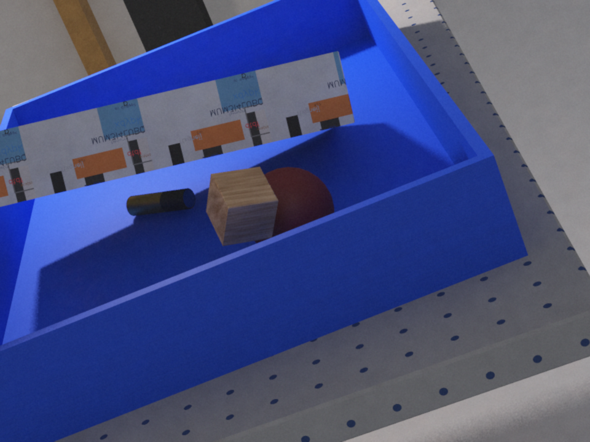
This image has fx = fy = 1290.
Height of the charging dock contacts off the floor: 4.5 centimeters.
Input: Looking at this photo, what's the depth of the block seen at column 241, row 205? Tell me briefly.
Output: Approximately 87.4 centimeters.
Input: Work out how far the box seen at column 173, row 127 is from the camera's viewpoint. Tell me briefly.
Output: Roughly 96.9 centimeters from the viewpoint.
